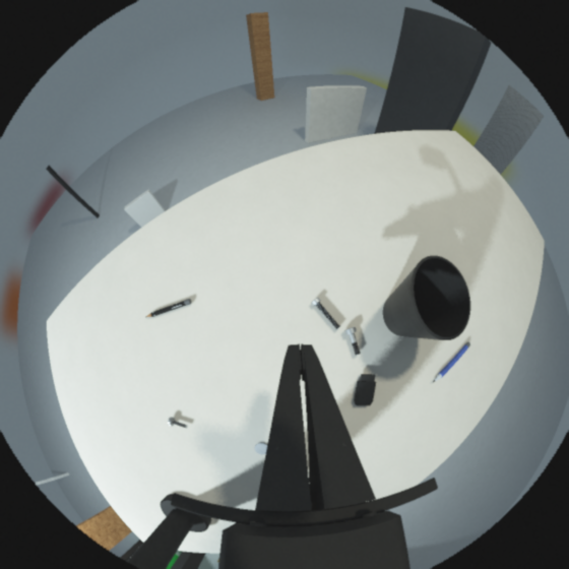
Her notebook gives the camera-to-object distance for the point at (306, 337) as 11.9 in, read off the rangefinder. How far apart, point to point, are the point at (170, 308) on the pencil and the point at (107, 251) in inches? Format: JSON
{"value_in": 90.3}

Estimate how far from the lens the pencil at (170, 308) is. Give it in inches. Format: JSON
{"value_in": 12.4}

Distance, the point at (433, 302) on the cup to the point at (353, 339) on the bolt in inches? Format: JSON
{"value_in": 6}

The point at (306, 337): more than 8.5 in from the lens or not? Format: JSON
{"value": true}

